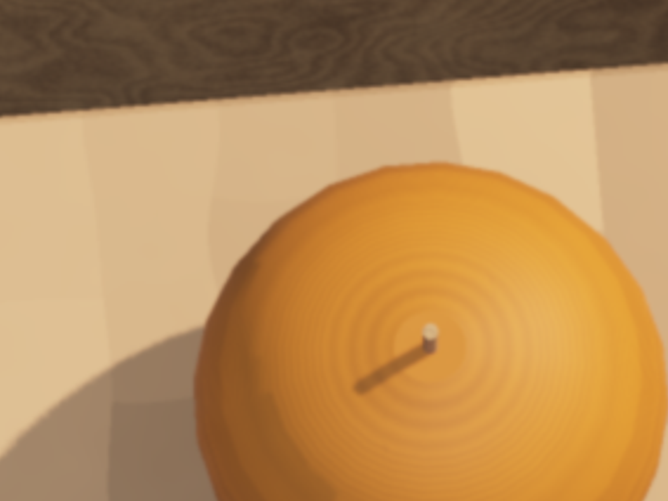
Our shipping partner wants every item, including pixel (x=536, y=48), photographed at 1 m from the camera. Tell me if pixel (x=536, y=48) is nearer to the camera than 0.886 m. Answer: Nope
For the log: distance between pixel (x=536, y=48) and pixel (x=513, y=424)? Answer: The Euclidean distance from pixel (x=536, y=48) to pixel (x=513, y=424) measures 0.561 m.
